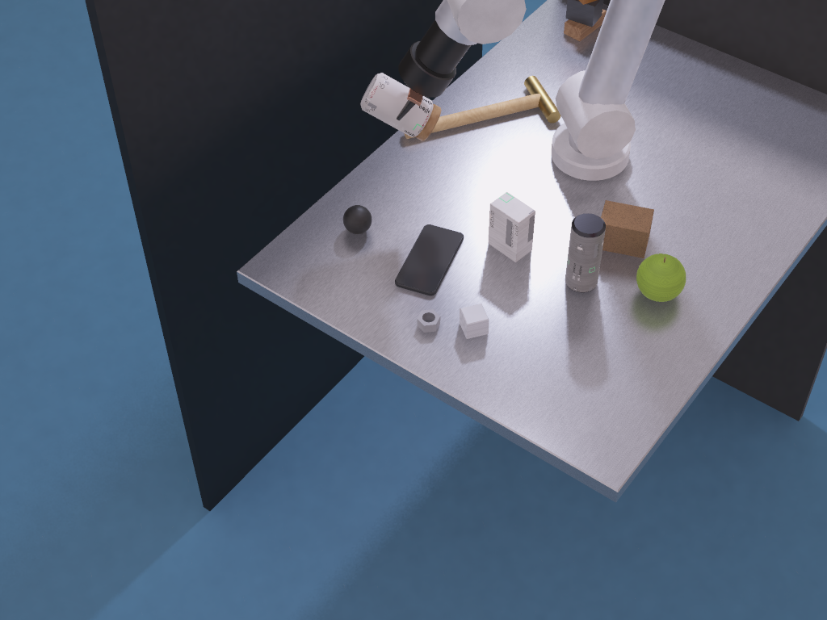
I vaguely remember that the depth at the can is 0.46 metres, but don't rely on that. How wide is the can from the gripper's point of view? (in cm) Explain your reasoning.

Depth ≈ 203.4 cm
Edge pixels: (569, 250), (601, 254)
Apparent size = √((601 - 569)² + (254 - 250)²) = 32 px
Focal length ≈ 1300 px
Actual size = depth · apparent size / focal length = 203.4 · 32 / 1300 = 5.0 cm
